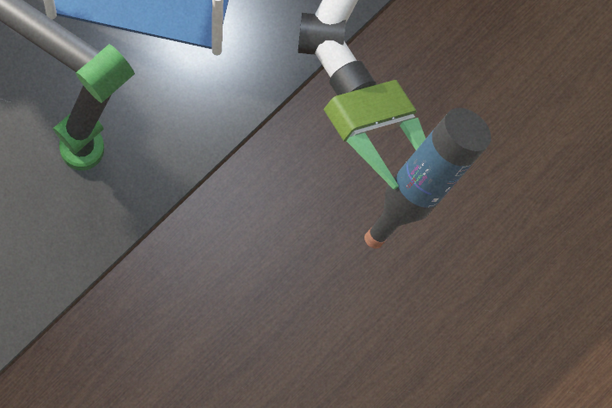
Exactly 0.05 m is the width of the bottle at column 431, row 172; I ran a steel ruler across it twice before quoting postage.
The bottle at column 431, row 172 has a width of 0.05 m.
